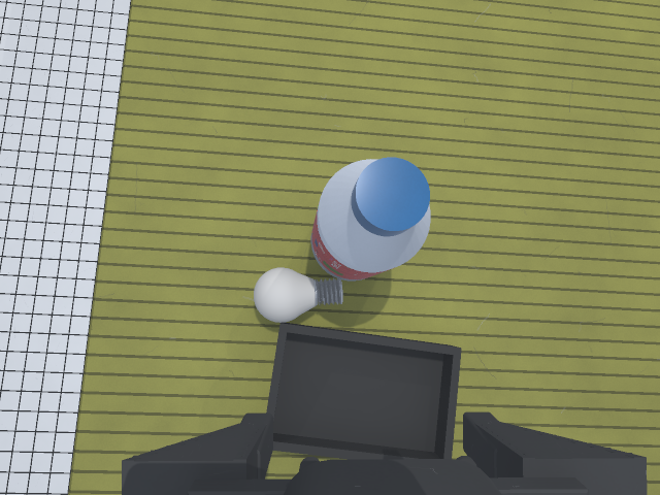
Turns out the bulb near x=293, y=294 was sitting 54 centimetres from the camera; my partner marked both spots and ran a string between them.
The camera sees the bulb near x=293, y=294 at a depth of 54 centimetres.
